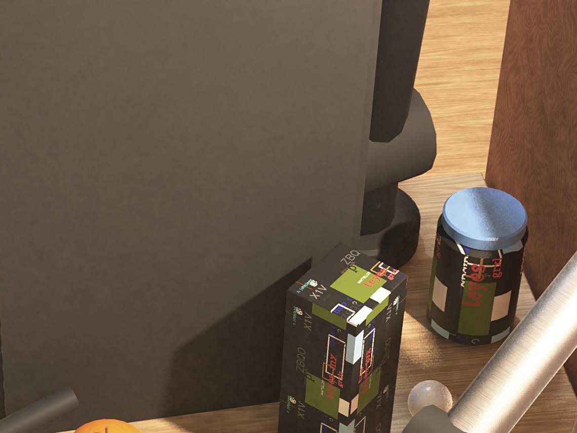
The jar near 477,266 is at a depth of 1.79 metres.
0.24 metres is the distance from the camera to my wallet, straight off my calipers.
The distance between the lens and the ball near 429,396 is 1.75 metres.
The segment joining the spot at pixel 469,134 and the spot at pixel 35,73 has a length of 1.98 metres.
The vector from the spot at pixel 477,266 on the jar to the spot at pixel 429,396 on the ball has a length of 0.13 metres.
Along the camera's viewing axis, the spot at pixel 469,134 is 3.41 metres out.
